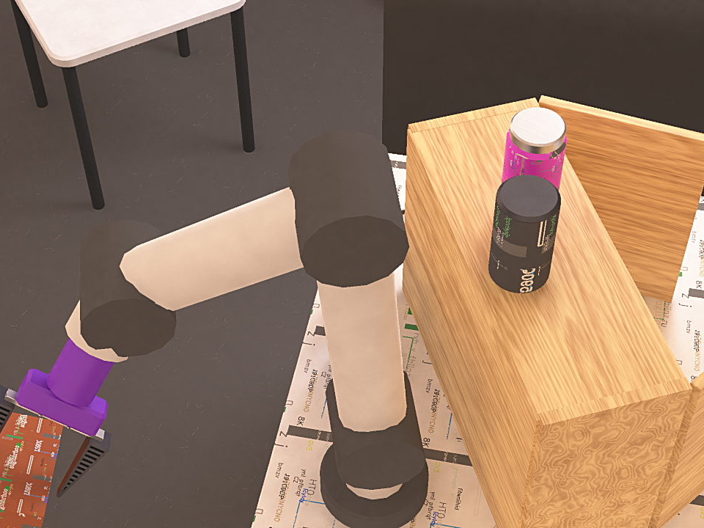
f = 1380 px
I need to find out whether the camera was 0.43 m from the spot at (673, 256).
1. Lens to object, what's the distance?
1.78 m.
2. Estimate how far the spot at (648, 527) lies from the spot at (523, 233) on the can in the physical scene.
0.44 m.
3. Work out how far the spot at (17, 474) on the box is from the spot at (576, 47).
1.13 m.
